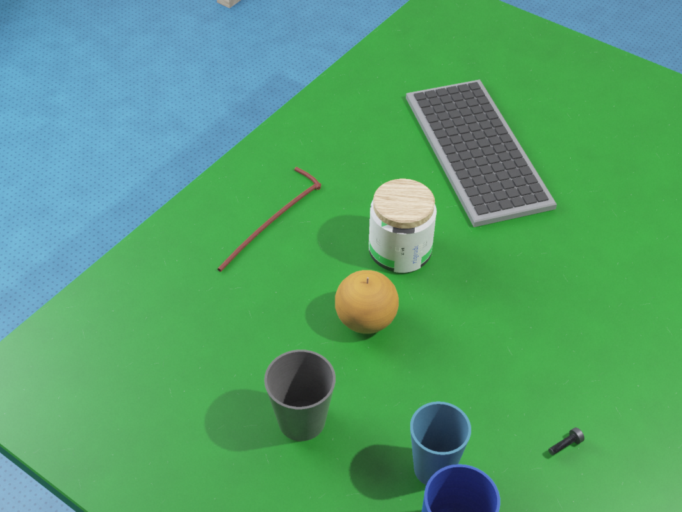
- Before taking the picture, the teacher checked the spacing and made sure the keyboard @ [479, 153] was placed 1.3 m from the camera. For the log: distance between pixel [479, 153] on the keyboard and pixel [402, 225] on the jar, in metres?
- 0.239 m
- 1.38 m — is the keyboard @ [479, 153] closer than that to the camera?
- Yes
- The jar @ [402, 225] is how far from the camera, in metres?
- 1.117 m
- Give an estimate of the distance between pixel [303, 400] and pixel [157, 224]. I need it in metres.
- 0.325 m
